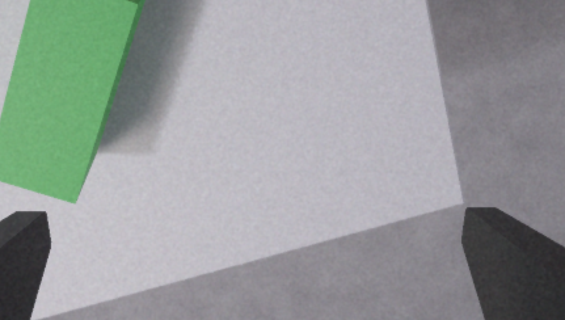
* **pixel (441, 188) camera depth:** 51.8 cm
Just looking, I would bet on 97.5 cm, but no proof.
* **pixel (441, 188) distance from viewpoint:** 51.8 cm
